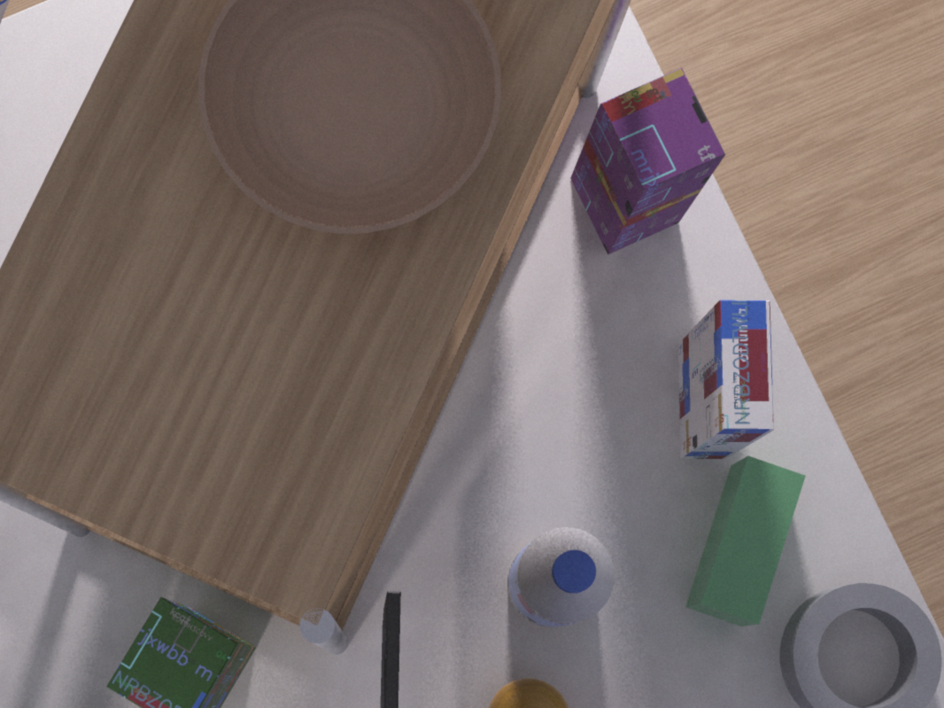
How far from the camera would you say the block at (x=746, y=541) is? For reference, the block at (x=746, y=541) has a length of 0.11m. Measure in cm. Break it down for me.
Physical size ~ 11.0 cm, as given
Edges: (721, 619), (770, 463)
Size in pixels = sqrt((770 - 721)**2 + (619 - 463)**2) = 164 px
Focal length ~ 1840 px
Depth = focal length * physical size / size in pixels = 1840 * 11.0 / 164 = 123.4 cm
